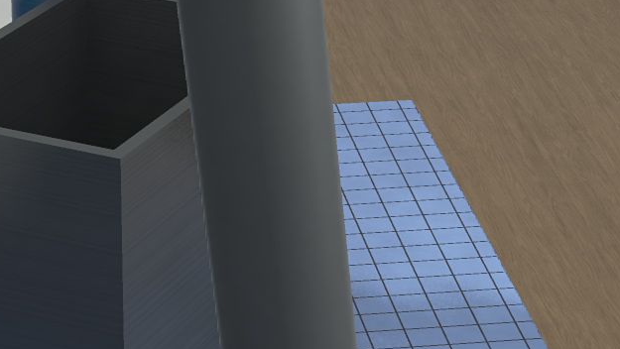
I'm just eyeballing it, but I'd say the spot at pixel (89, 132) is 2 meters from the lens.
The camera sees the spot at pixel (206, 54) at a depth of 1.3 meters.
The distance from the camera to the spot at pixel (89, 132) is 2.07 meters.
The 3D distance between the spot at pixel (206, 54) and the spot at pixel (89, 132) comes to 0.78 meters.
